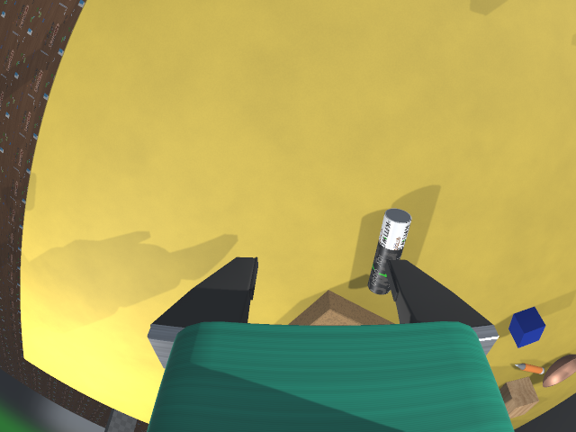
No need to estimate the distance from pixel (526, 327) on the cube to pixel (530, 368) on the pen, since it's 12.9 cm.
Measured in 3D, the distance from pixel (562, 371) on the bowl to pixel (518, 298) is 23.9 cm.
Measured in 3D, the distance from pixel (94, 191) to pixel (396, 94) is 17.4 cm.
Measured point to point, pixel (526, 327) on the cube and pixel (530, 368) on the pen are 12.9 cm apart.
